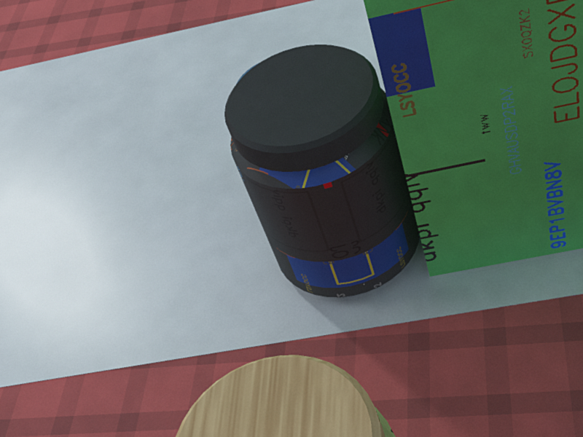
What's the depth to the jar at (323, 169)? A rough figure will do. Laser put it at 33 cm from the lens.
The depth is 33 cm.
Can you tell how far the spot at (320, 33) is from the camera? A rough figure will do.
51 cm from the camera.
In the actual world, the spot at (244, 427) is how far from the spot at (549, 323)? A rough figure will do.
Straight line: 17 cm.
